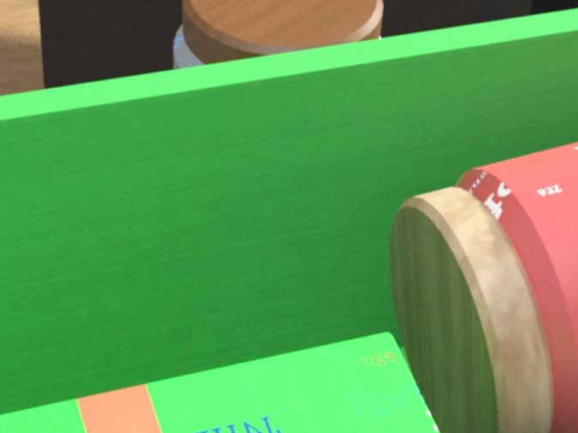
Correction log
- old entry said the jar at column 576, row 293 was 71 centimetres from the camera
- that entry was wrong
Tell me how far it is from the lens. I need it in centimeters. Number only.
34
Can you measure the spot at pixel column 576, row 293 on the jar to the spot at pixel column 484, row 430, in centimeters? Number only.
4
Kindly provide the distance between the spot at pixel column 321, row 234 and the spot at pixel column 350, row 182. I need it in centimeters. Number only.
2
